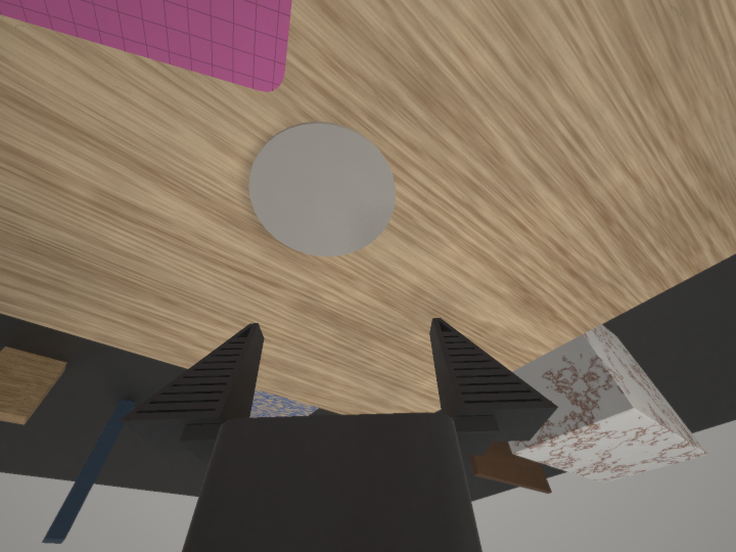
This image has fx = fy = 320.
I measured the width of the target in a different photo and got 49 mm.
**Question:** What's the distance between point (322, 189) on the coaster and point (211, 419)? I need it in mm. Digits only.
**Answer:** 148

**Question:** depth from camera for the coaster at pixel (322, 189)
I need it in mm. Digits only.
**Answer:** 209

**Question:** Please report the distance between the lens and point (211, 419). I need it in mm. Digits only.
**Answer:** 106

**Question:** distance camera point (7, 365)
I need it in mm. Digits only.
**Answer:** 1617

